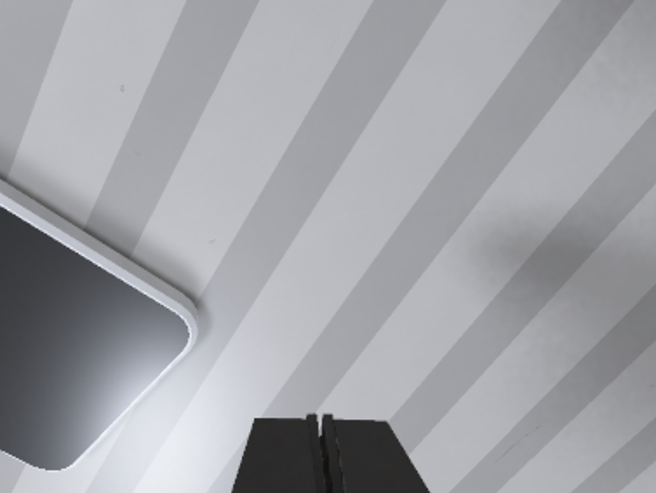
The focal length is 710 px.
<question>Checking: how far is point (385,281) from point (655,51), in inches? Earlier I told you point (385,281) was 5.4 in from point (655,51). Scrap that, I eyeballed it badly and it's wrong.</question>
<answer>Around 3.2 in, point to point.</answer>
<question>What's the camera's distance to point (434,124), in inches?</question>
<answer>Roughly 6.5 in from the viewpoint.</answer>
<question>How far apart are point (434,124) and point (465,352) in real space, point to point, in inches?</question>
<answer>That's roughly 2.8 in.</answer>
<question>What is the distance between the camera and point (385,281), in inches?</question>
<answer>Close to 7.4 in.</answer>
